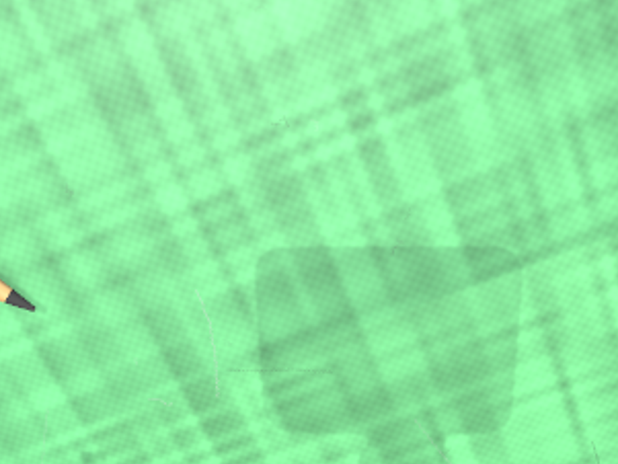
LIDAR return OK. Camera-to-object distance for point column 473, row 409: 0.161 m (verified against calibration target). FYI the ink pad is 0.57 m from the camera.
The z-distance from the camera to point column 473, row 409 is 0.161 m.
